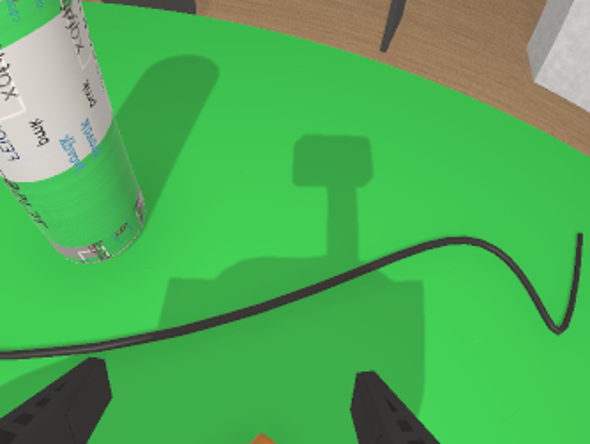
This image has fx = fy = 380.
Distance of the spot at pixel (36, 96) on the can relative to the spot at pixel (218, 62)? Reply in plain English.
19.2 cm
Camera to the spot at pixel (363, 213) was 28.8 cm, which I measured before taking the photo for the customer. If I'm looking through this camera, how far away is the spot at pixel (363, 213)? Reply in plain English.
According to the information above, 28.8 cm.
